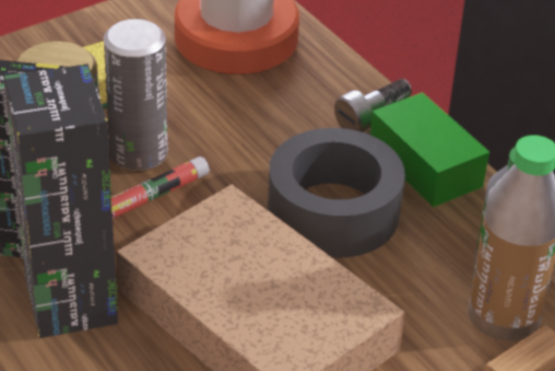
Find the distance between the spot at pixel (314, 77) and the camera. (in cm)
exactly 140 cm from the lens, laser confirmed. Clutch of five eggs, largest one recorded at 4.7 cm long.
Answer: 140
